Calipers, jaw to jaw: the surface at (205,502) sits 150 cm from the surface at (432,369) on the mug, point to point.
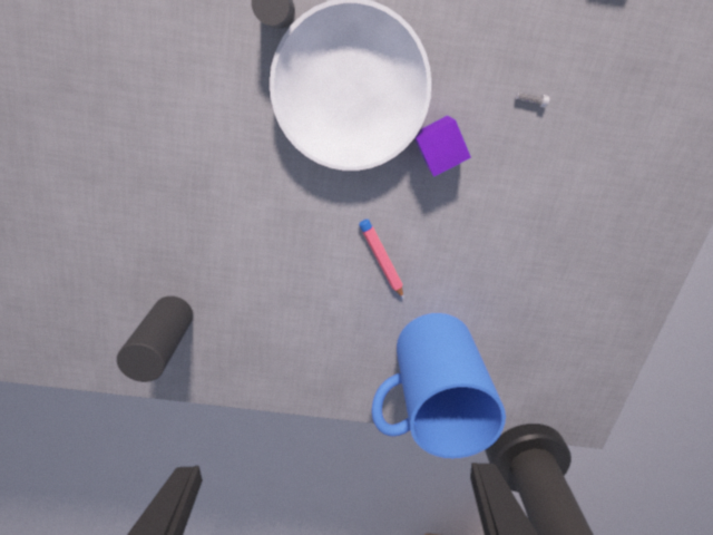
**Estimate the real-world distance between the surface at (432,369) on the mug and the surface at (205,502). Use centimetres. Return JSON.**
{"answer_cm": 150}

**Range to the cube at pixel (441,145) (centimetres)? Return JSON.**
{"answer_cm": 36.6}

